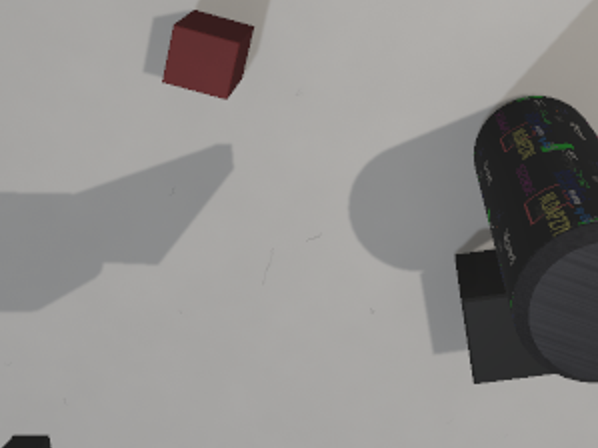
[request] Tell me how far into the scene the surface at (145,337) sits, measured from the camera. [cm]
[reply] 40.6 cm
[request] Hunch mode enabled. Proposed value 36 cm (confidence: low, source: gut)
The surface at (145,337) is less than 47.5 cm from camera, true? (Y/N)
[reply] Y
